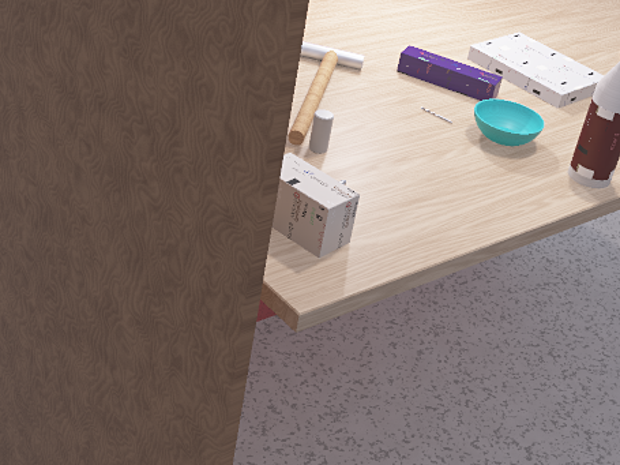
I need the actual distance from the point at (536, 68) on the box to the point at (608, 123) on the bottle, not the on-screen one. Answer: 0.37 metres
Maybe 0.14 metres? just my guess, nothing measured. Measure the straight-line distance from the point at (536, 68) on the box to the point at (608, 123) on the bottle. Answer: 0.37 metres
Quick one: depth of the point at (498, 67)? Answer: 1.96 metres
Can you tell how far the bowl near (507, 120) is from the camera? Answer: 1.79 metres
